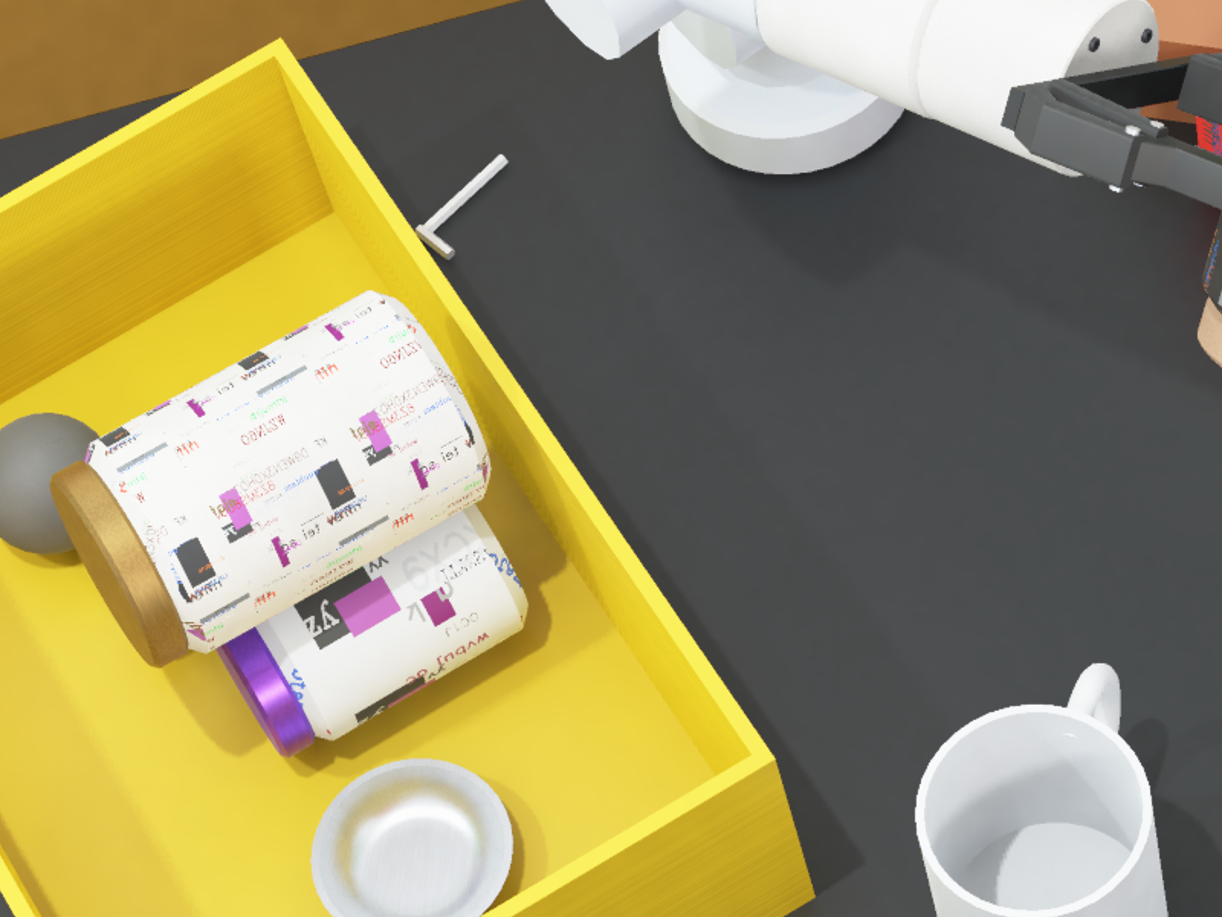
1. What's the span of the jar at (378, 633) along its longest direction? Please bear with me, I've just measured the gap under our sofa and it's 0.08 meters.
~0.11 meters
